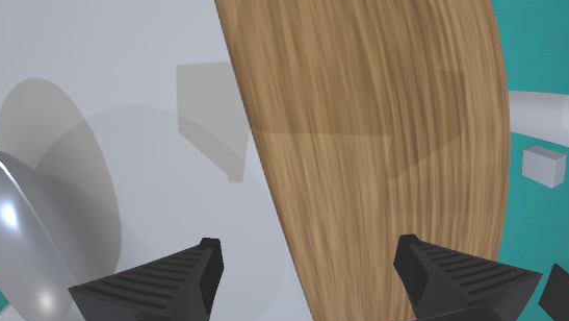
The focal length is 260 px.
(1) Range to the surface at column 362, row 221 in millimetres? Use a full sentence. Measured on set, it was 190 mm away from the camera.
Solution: The range from the camera to the surface at column 362, row 221 is 190 mm.
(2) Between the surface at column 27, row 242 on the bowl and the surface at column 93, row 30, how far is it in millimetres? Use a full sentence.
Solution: A string stretched from the surface at column 27, row 242 on the bowl to the surface at column 93, row 30 would measure 265 mm.
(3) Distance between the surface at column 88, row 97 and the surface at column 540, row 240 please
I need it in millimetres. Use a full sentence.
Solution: Measured point to point, the surface at column 88, row 97 and the surface at column 540, row 240 are 2801 mm apart.
